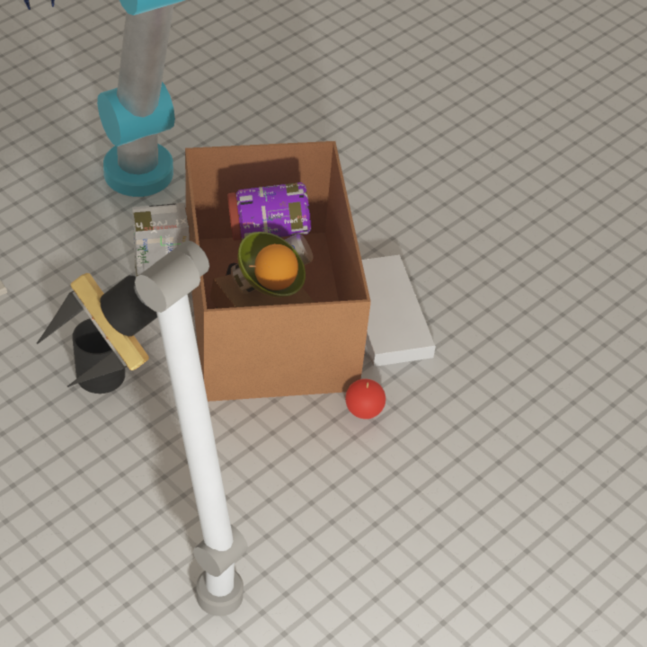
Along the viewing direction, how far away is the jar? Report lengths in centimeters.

239 cm

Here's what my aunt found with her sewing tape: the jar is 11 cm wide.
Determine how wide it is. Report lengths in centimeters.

11 cm

